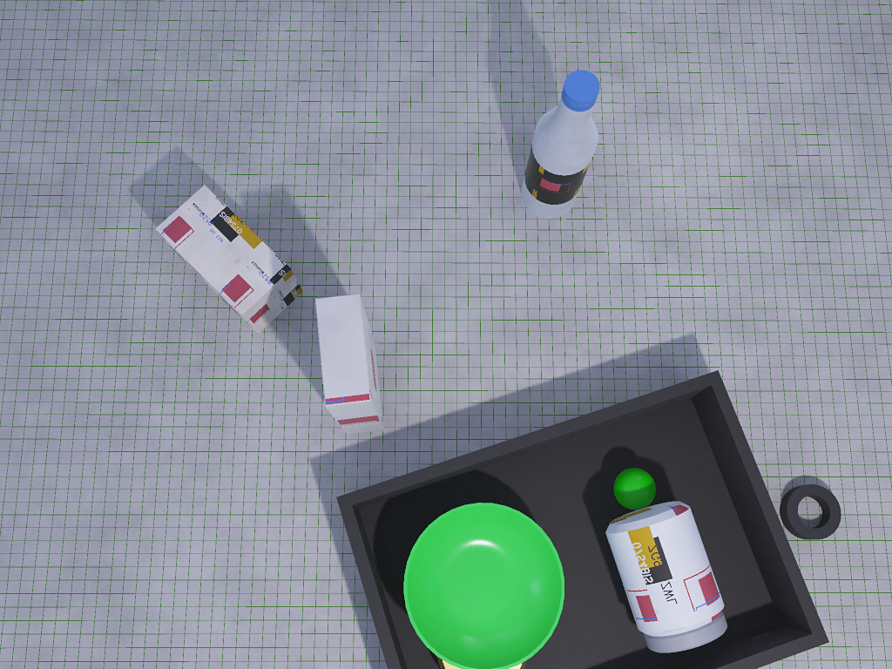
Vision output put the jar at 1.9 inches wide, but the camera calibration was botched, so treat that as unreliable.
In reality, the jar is 3.1 inches wide.
